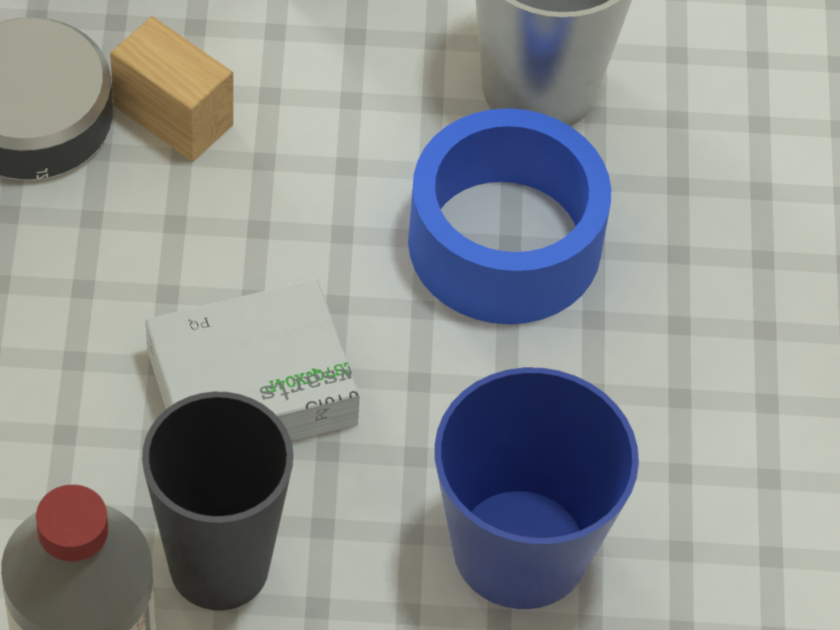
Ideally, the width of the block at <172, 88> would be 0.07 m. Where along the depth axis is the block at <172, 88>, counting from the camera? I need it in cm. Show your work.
True size ≈ 7.3 cm
Edges: (115, 47), (228, 128)
Apparent size = √((228 - 115)² + (128 - 47)²) = 139 px
Focal length ≈ 2950 px
Distance = focal length · true size / apparent size = 2950 · 7.3 / 139 = 154.9 cm
